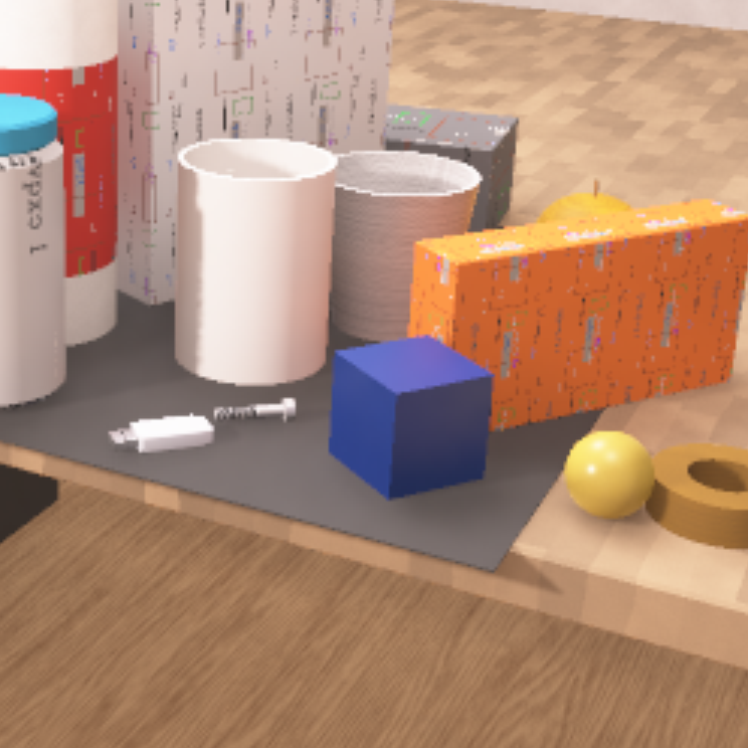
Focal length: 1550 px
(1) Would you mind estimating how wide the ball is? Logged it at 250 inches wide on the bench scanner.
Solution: I think there's been a mix-up: it looks like 1.4 inches, not 250 inches.
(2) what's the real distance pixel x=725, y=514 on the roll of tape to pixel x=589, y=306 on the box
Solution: About 5.6 inches
